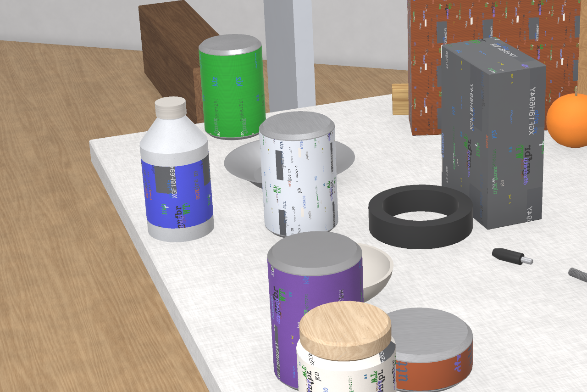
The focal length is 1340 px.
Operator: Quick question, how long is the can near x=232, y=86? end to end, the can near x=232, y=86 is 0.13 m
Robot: The answer is 0.13 m.
